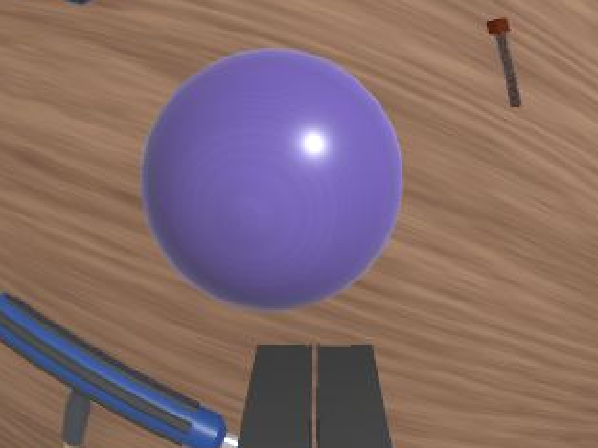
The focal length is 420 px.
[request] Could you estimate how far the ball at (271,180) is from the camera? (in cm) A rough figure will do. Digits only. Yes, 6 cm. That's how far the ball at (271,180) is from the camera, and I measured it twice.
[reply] 6
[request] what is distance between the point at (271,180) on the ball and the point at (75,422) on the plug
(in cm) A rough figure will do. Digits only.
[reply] 14
